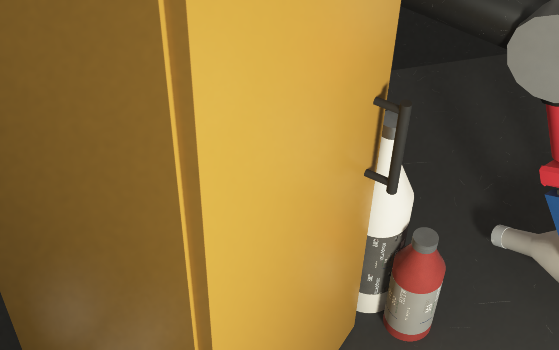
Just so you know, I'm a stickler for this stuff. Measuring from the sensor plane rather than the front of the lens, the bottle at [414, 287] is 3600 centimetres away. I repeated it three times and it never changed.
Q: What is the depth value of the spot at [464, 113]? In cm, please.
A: 132.4 centimetres
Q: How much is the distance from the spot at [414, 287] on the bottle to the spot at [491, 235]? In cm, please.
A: 25.8 centimetres
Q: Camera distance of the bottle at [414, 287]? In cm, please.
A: 3600 centimetres can't be right. It looks like about 92 centimetres.
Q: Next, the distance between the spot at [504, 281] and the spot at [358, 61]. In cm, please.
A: 54.7 centimetres
